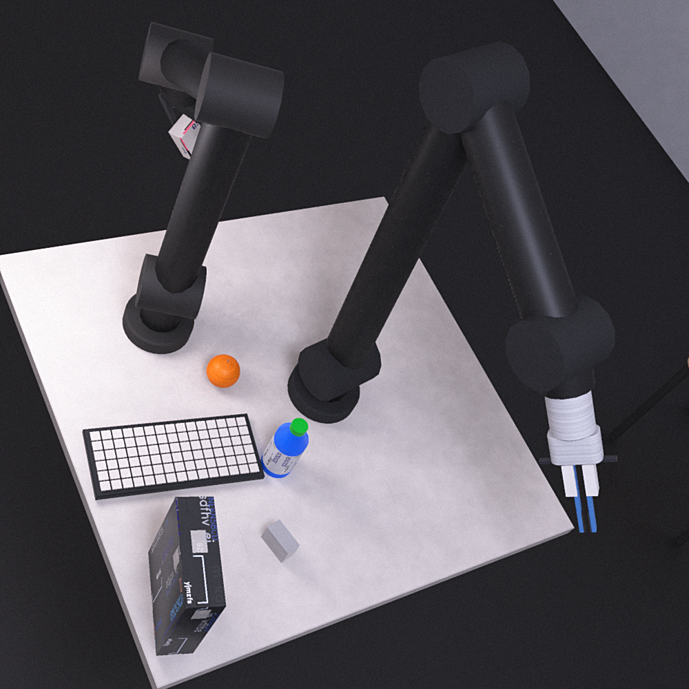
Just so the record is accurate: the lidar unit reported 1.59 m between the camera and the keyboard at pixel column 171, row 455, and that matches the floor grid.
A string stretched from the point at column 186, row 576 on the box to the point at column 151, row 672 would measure 0.2 m.
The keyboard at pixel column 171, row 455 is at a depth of 1.59 m.
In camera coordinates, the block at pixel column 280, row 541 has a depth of 1.55 m.
